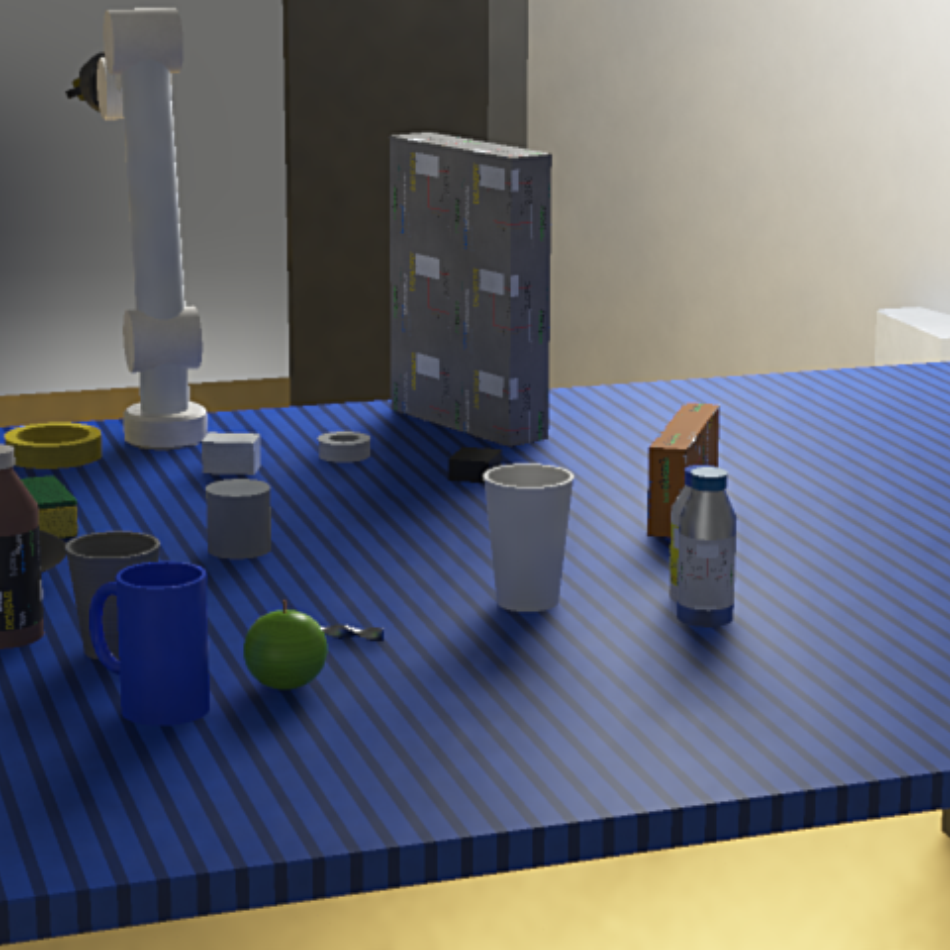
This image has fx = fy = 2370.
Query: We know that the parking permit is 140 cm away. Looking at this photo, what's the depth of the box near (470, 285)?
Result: About 256 cm.
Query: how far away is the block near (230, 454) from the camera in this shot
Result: About 242 cm.
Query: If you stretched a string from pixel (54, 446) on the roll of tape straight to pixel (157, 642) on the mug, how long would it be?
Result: About 75 cm.
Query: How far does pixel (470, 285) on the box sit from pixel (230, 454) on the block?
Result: About 33 cm.
